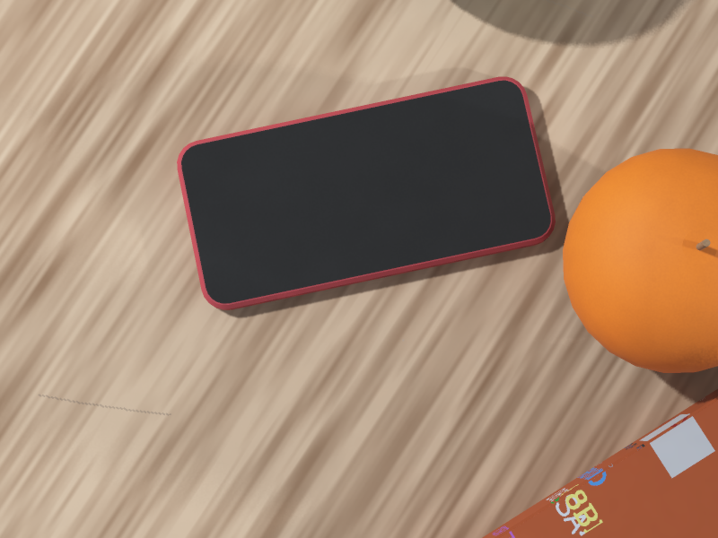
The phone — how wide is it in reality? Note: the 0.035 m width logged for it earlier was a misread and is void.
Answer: 0.069 m
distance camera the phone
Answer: 0.555 m
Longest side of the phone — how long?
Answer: 0.142 m
